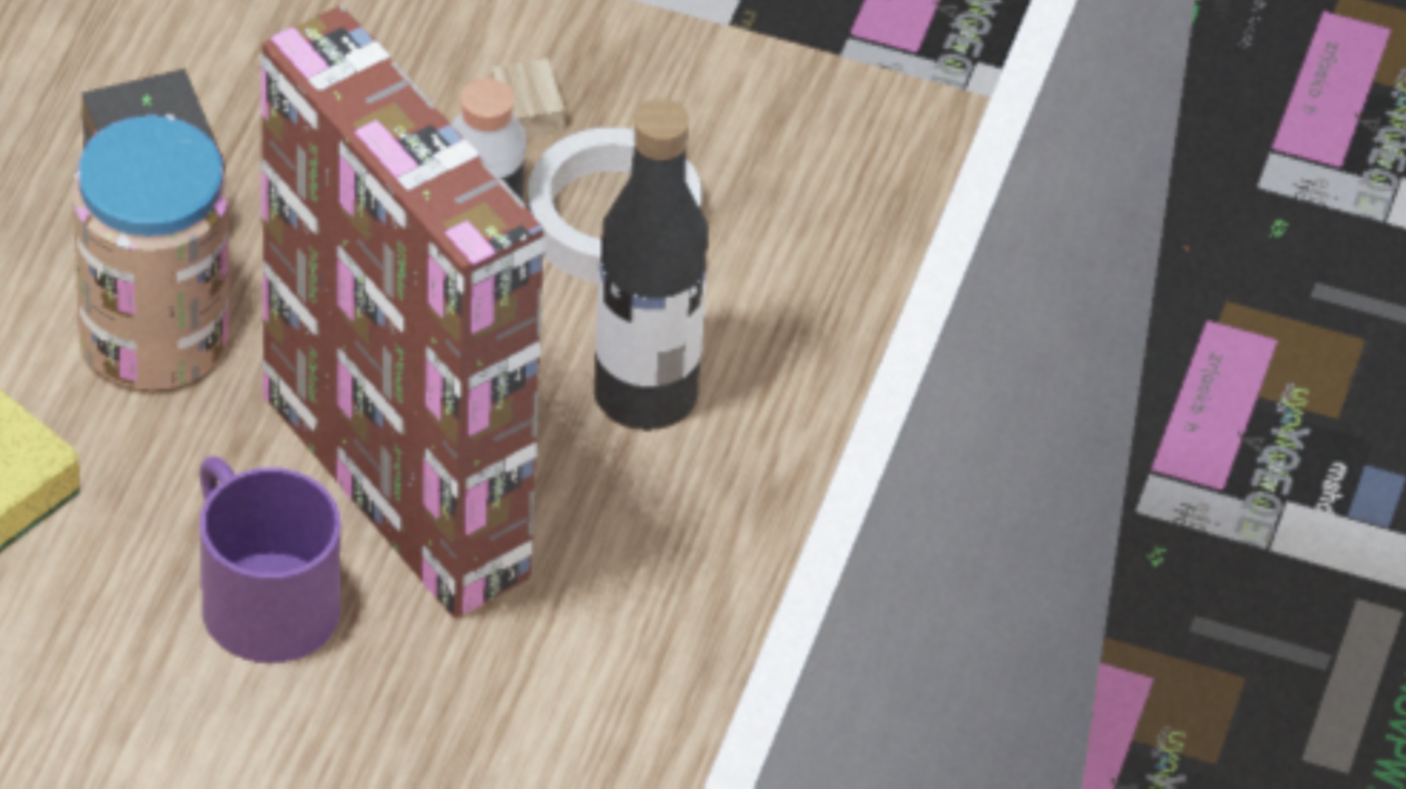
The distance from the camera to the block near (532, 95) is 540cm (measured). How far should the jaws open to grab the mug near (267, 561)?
10cm
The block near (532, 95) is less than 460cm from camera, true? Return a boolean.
false
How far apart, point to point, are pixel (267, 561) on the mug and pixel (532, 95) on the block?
50cm
